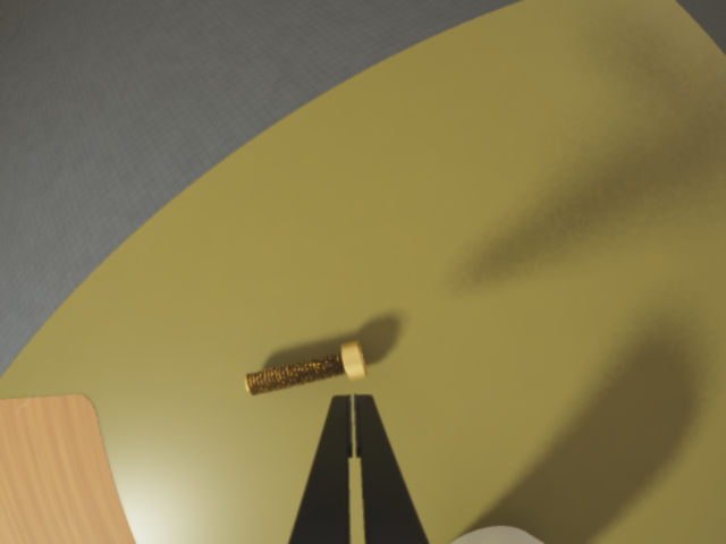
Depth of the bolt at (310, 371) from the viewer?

137 mm

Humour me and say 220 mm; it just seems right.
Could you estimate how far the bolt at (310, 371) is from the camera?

137 mm

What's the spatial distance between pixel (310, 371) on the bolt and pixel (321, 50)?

1084 mm

